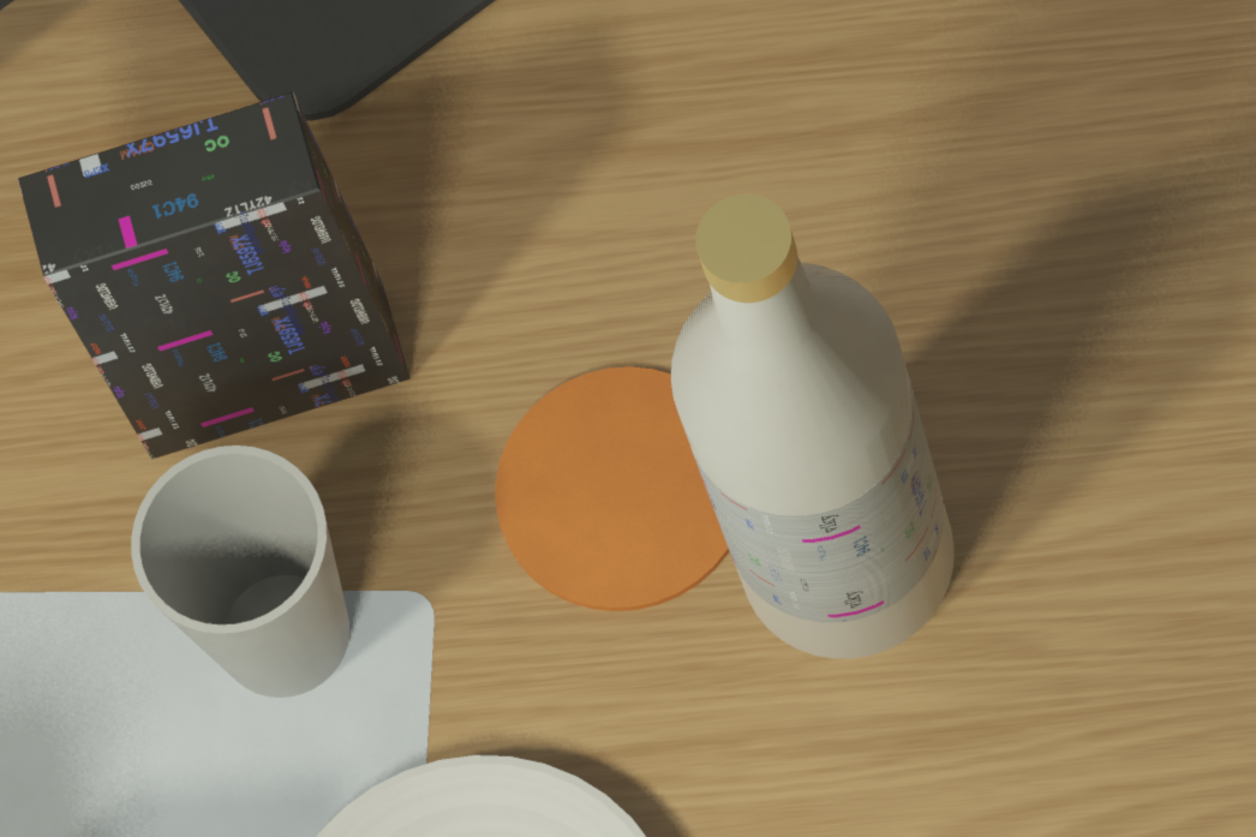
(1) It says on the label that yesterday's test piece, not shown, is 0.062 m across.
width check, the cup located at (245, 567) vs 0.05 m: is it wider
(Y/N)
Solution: Y
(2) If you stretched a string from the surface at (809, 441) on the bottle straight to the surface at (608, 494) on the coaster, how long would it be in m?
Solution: 0.22 m
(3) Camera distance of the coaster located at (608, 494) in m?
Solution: 2.36 m
